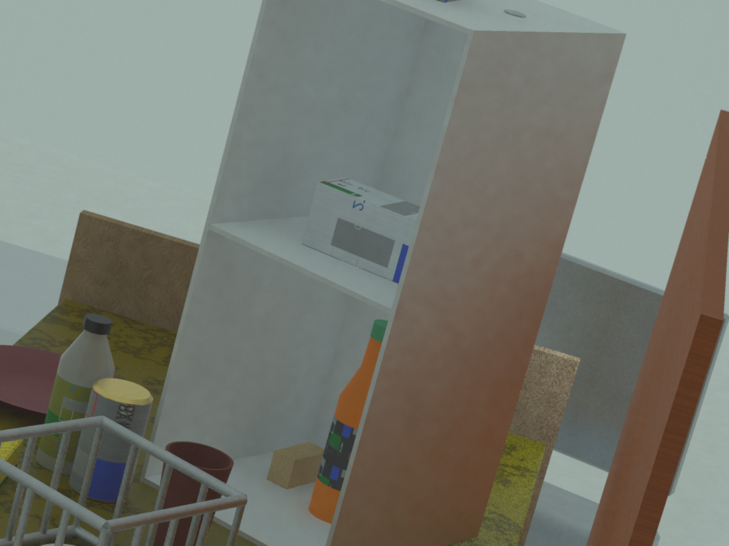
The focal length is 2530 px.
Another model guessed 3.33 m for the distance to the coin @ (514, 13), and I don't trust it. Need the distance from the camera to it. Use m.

2.67 m.

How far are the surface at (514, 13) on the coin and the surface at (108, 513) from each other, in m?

0.68 m.

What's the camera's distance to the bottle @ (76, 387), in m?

2.74 m.

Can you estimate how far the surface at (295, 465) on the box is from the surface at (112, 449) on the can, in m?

0.27 m.

